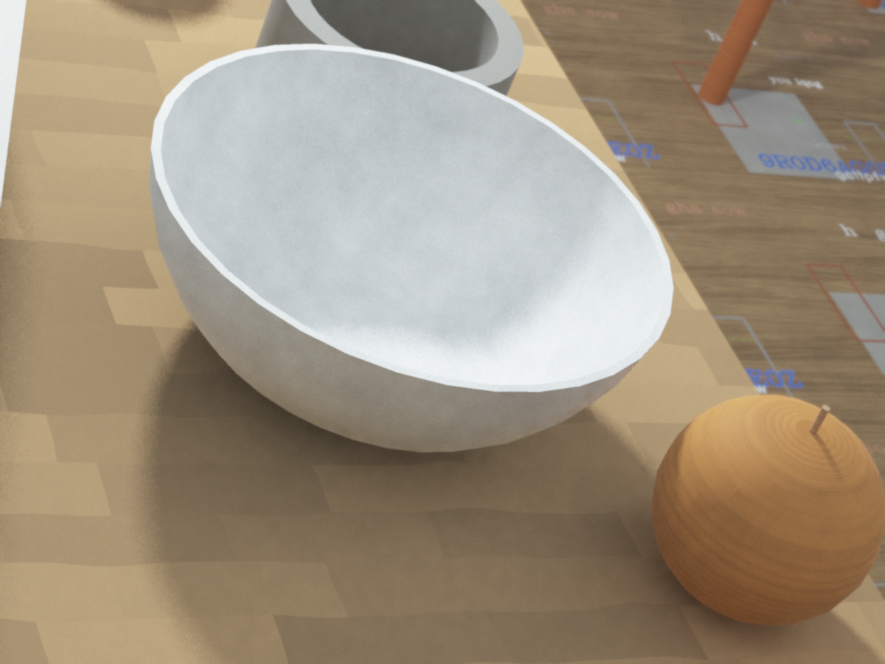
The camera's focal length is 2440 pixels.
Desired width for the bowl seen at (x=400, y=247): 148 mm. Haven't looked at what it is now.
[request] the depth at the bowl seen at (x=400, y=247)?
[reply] It's about 862 mm away.
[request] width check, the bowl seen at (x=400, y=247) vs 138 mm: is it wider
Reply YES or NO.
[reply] YES
